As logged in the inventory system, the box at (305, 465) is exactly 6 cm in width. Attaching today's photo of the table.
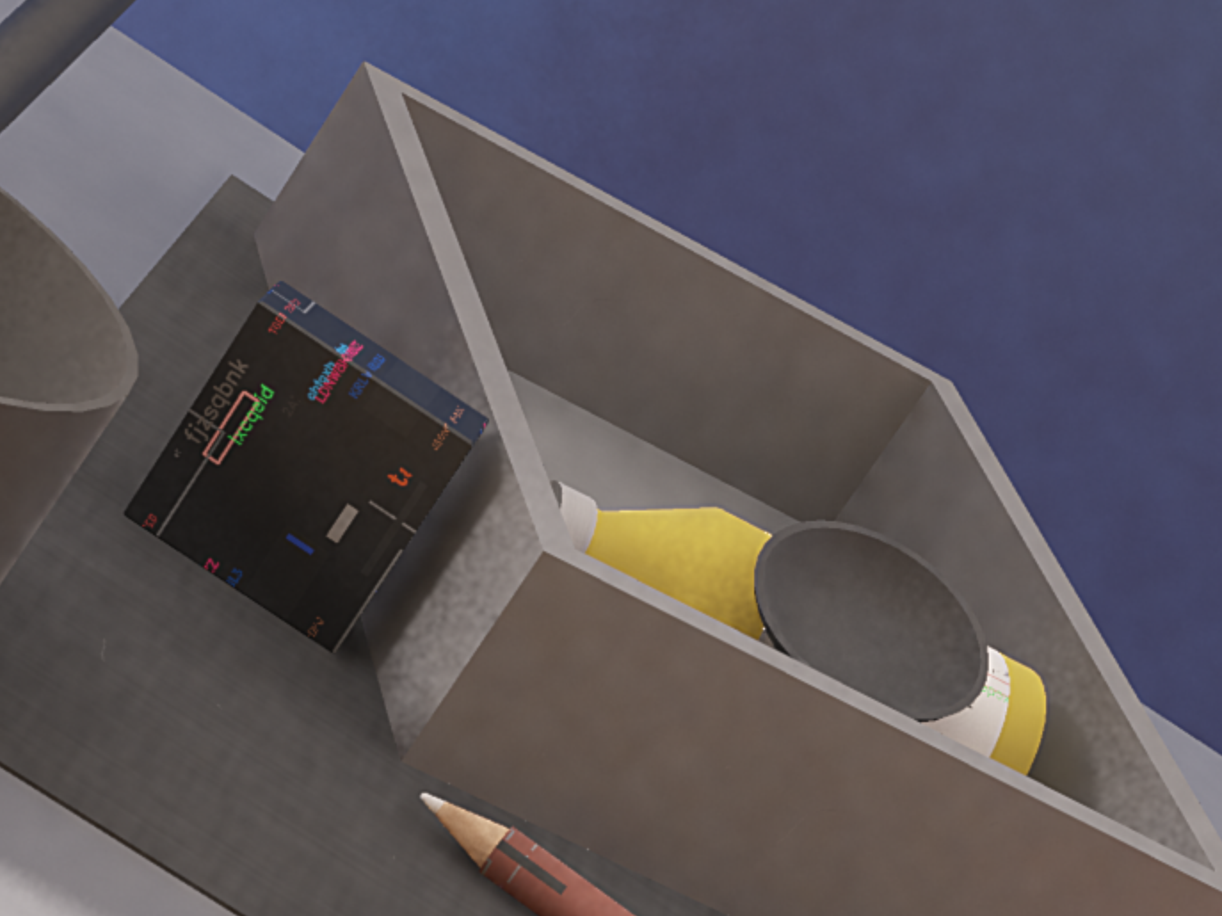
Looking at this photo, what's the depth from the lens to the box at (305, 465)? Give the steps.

True size ≈ 6.0 cm (your figure)
Edges: (198, 395), (411, 537)
Apparent size = √((411 - 198)² + (537 - 395)²) = 256 px
Focal length ≈ 4390 px
Depth = focal length · true size / apparent size = 4390 · 6.0 / 256 = 102.9 cm
